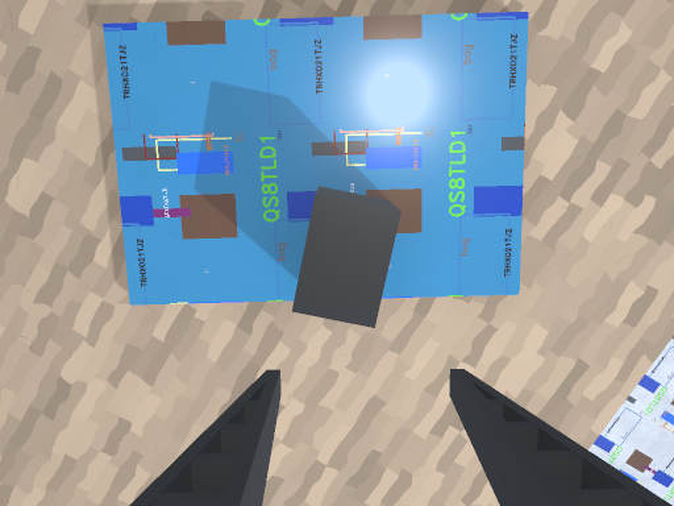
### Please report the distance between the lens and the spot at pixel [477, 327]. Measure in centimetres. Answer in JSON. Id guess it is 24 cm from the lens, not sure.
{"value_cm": 31.7}

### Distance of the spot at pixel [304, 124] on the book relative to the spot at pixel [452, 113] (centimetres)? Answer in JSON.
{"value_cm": 7.6}

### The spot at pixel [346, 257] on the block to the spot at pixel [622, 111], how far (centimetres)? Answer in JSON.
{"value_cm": 17.7}

